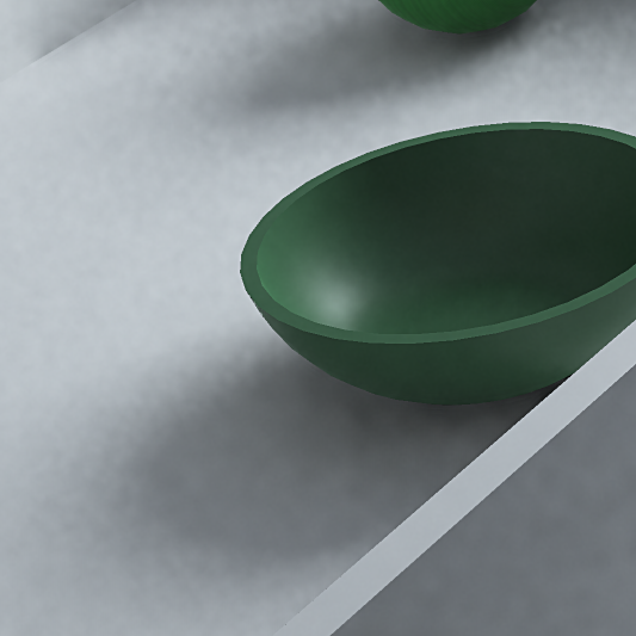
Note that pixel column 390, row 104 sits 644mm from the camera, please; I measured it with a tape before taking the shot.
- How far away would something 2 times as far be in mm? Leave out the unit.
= 1288
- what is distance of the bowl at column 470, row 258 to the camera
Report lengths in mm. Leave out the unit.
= 553
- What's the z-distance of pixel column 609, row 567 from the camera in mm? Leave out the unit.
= 363
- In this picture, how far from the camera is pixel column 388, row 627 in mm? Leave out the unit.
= 327
